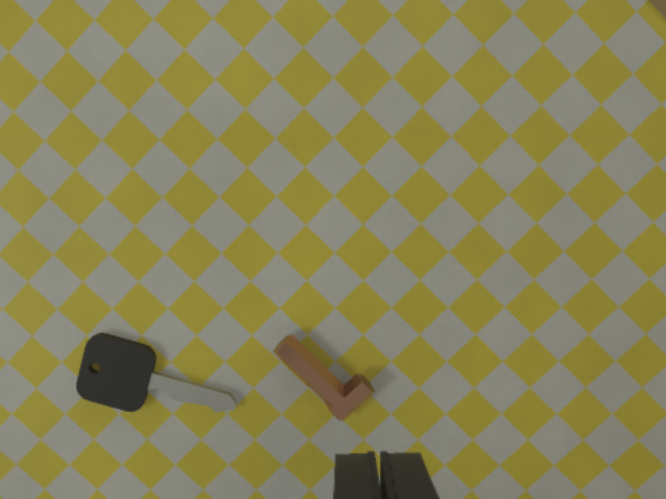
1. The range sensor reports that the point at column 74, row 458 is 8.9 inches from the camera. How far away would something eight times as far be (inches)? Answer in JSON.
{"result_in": 71.2}
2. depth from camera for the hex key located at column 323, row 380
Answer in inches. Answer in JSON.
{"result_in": 8.4}
